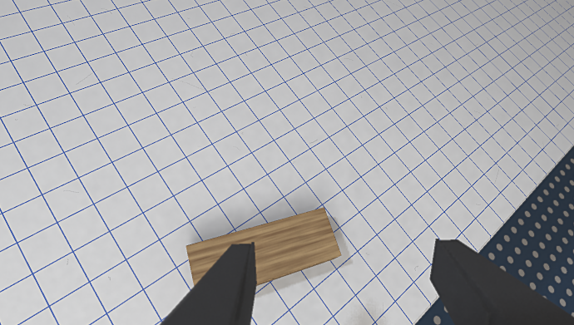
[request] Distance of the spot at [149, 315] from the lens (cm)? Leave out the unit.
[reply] 17.9
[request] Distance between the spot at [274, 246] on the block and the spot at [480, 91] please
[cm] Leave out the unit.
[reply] 24.3
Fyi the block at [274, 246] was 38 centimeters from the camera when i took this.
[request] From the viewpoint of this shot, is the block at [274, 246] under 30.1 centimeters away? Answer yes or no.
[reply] no
